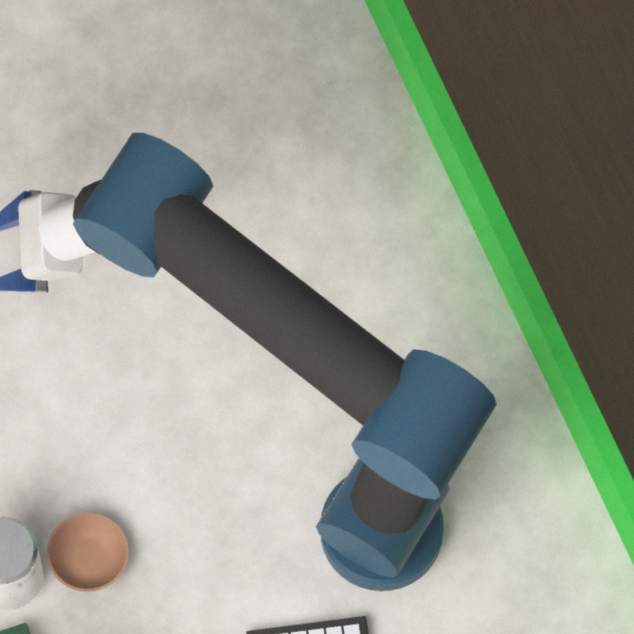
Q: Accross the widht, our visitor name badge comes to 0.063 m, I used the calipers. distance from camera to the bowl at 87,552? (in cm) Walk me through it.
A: Real span ≈ 8.7 cm
Endpoints: (59, 580), (116, 523)
Span in pixels = √((116 − 59)² + (580 − 523)²) = 81 px
Focal length ≈ 4220 px
Distance from the camera = focal length × real span ÷ span in pixels = 4220 × 8.7 ÷ 81 = 453.3 cm
